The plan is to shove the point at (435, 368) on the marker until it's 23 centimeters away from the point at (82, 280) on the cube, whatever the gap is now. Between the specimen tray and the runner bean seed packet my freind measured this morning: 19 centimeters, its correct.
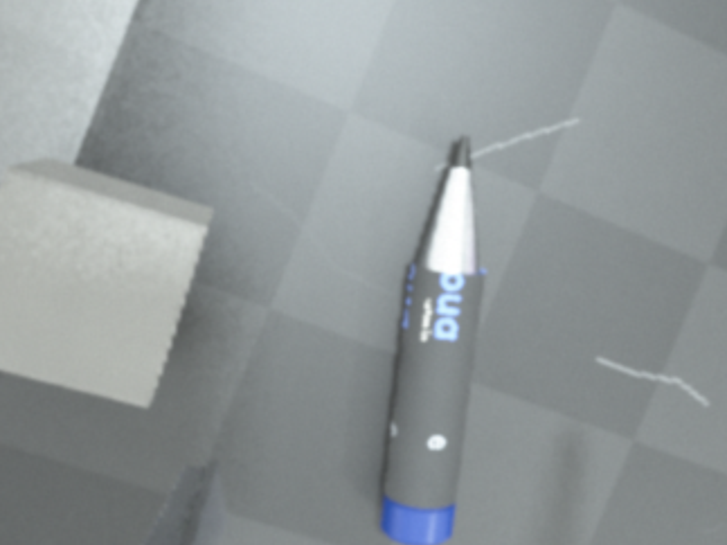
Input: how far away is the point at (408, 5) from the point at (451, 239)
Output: 5.7 centimeters
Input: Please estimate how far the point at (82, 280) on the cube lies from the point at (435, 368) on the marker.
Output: 8 centimeters
